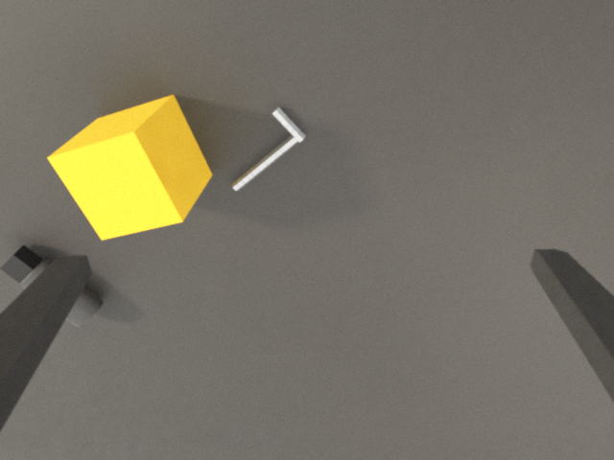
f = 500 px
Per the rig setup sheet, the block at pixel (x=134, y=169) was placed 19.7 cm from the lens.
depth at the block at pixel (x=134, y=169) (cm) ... 19.7
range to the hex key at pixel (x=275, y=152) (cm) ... 22.6
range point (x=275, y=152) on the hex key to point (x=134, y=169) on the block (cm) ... 6.2
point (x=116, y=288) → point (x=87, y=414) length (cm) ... 14.3
